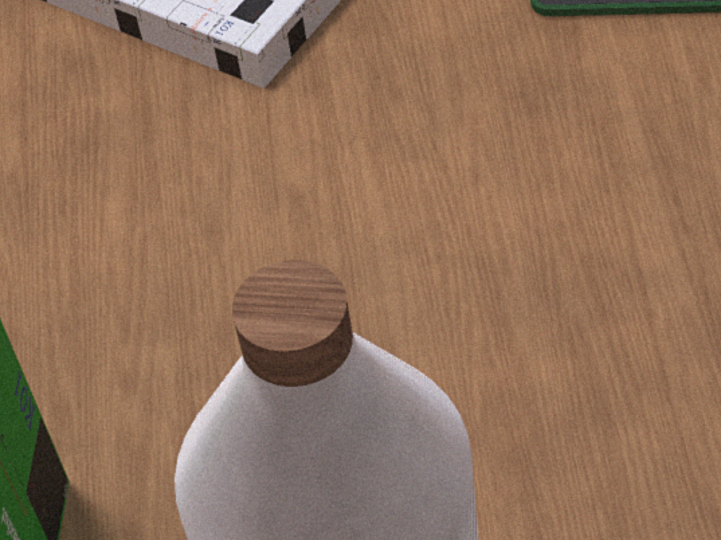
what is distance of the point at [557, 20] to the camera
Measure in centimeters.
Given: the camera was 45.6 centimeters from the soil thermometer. 96.8 centimeters.
